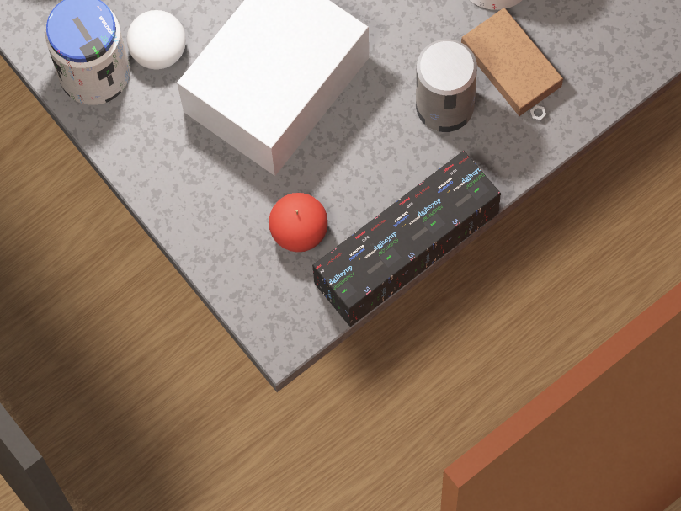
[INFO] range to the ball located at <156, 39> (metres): 2.8
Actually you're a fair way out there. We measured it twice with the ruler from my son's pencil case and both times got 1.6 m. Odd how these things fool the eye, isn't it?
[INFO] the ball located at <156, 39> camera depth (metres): 1.6
